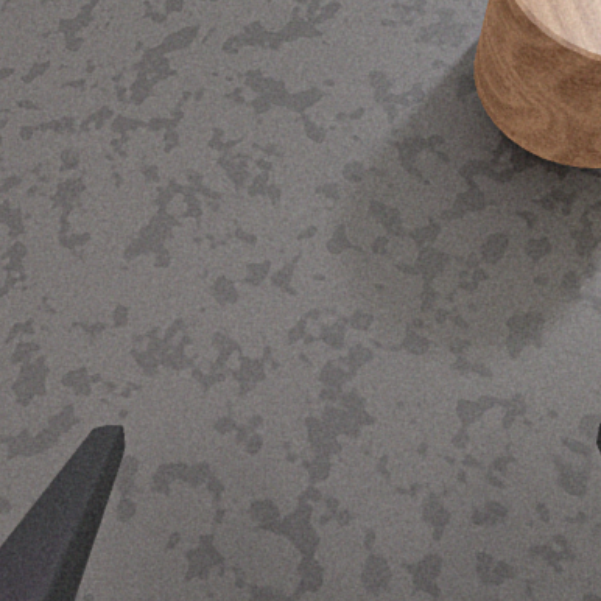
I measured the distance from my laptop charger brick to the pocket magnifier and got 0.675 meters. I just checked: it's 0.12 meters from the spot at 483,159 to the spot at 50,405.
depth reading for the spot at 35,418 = 0.166 meters
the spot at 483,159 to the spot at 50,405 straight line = 0.12 meters
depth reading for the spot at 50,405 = 0.167 meters
